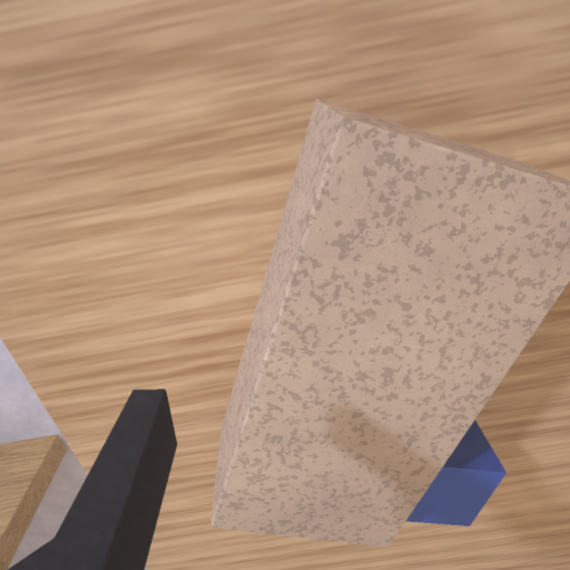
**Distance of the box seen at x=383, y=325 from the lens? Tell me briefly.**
Maybe 12.1 cm.

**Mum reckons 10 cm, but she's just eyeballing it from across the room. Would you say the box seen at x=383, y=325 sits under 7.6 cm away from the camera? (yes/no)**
no

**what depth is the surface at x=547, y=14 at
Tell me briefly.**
About 12.9 cm.

